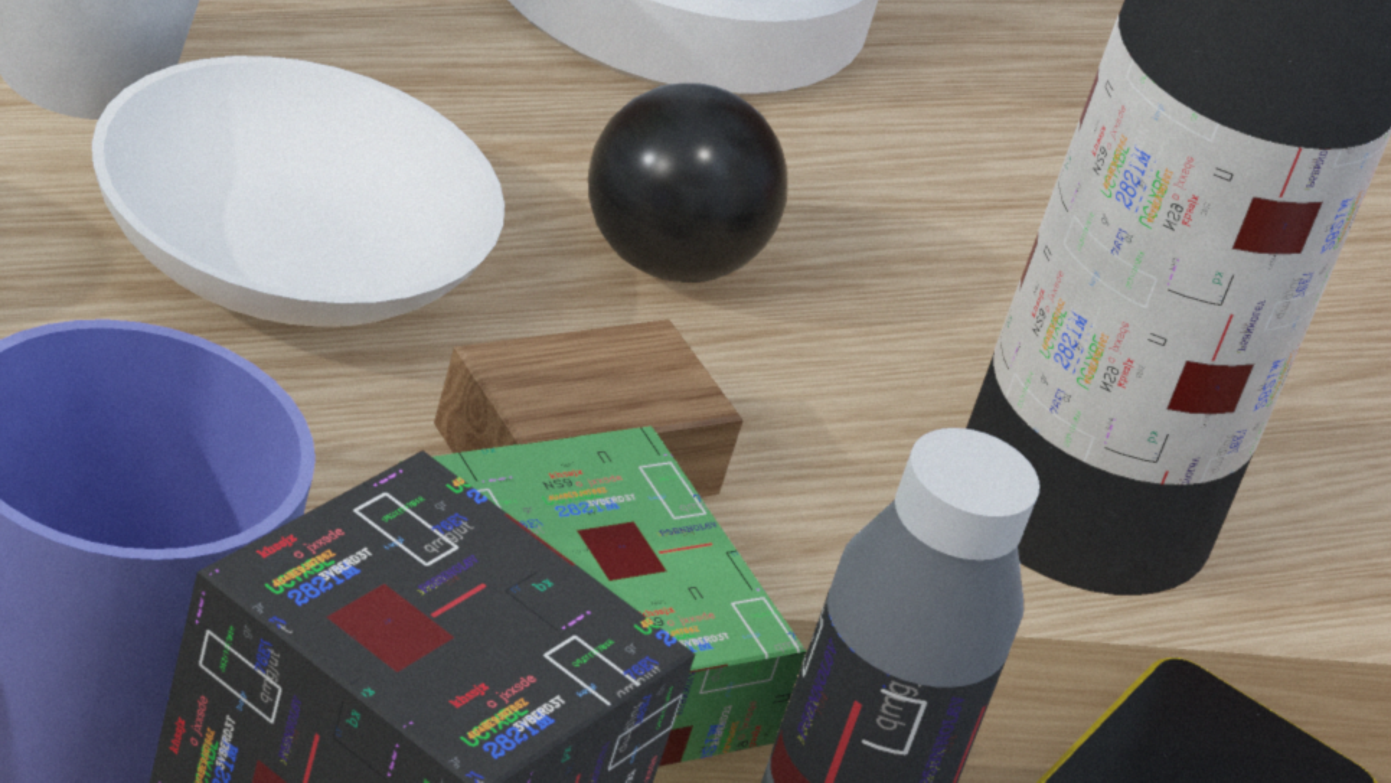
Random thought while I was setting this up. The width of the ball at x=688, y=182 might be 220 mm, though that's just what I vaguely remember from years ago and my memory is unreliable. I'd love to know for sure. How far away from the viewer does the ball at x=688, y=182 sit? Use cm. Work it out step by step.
Physical span ≈ 5.5 cm
Opposite edges: (588, 182), (787, 182)
Apparent span = 787 - 588 = 199 px
Focal length ≈ 3570 px
Distance = focal length * physical span / apparent span = 3570 * 5.5 / 199 = 98.7 cm
